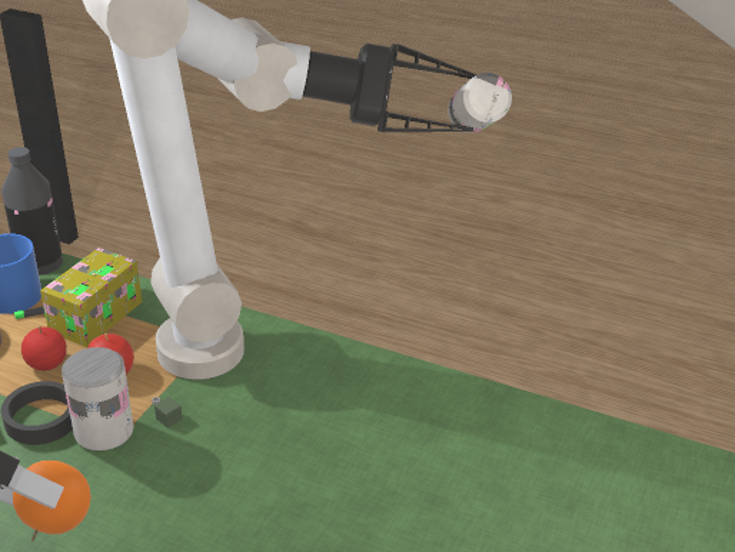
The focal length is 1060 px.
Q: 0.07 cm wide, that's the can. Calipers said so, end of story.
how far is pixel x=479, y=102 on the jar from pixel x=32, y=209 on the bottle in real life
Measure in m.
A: Approximately 0.65 m.
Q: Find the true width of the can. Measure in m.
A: That 0.07 cm doesn't fit this picture. I'd estimate 0.07 m.
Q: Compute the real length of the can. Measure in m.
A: 0.13 m end to end.
